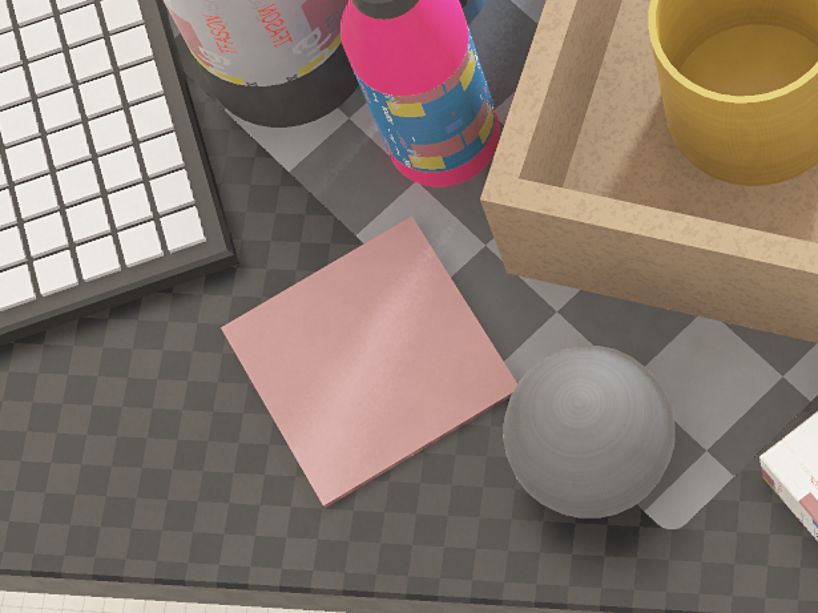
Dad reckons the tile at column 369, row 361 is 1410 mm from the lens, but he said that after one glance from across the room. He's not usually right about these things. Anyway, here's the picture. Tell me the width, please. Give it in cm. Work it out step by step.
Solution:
Depth ≈ 109.1 cm
Opposite edges: (273, 417), (465, 304)
Size in the image = √((465 - 273)² + (417 - 304)²) = 223 px
Focal length ≈ 2600 px
Physical size = depth · size in the image / focal length = 109.1 · 223 / 2600 = 9.4 cm
